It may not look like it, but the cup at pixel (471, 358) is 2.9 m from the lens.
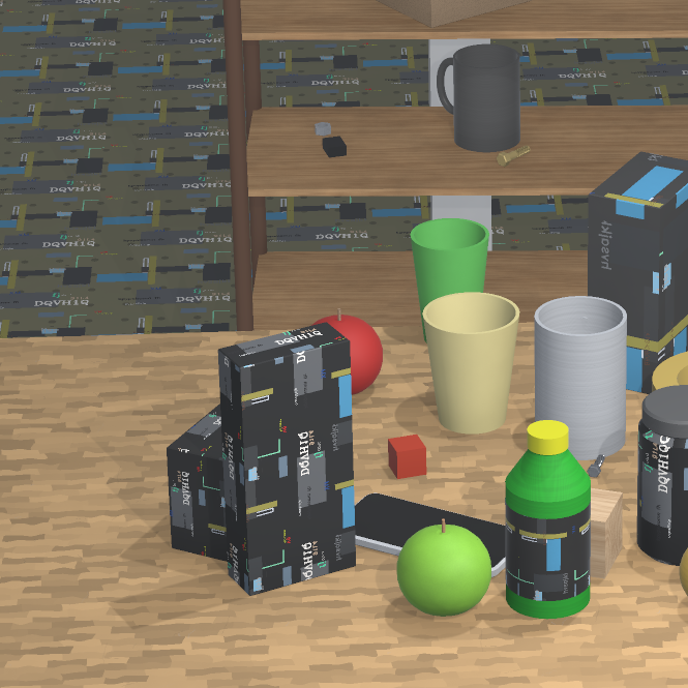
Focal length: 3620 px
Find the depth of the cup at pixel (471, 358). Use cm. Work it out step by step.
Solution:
Depth ≈ 290.0 cm, as given
So the depth is 290.0 cm.
